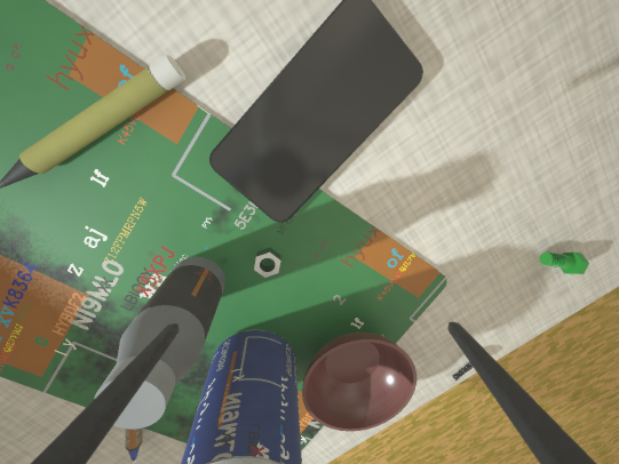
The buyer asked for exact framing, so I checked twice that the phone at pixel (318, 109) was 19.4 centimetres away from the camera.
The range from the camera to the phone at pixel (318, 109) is 19.4 centimetres.
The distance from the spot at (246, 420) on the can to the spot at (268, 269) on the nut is 10 centimetres.
